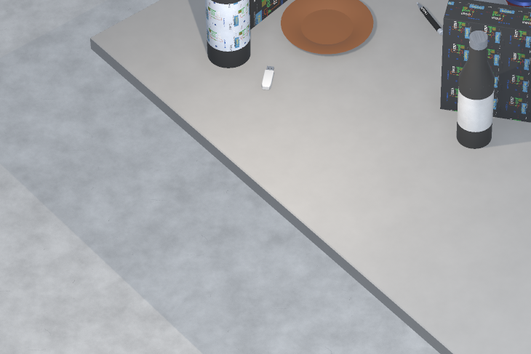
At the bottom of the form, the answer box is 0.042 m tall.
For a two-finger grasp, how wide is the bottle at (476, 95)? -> approx. 0.06 m
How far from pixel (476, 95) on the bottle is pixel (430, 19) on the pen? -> approx. 0.34 m
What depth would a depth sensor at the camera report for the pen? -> approx. 4.95 m
